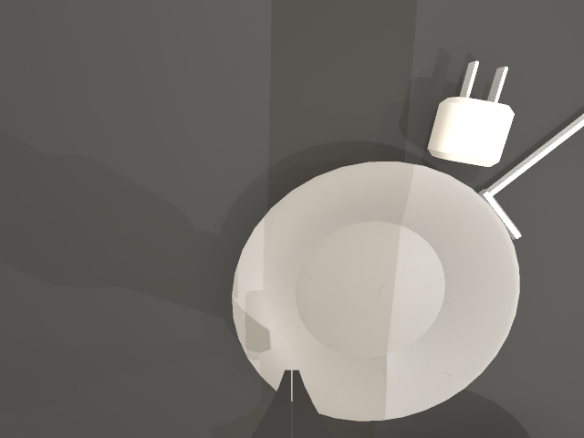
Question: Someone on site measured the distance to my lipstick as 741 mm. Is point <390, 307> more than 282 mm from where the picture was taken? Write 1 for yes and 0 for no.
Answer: 0

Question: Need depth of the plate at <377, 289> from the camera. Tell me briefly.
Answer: The depth is 194 mm.

